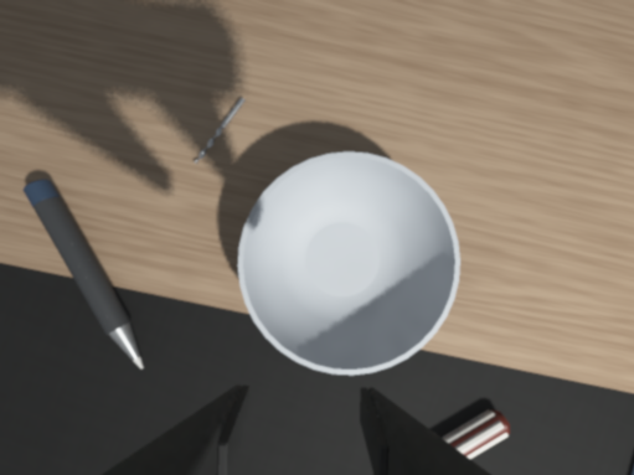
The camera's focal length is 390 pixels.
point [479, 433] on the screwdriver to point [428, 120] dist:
0.216 m
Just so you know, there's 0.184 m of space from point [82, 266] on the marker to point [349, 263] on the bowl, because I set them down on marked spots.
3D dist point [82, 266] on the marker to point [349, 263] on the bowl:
0.184 m
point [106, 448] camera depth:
0.281 m
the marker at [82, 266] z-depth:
0.264 m
